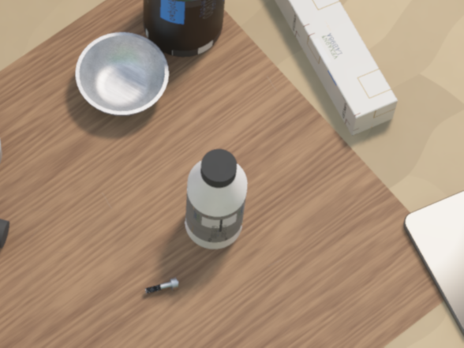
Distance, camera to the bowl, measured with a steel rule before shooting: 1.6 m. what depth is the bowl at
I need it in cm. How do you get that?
Distance from the camera = 160.0 cm (from the question)
Answer: 160.0 cm
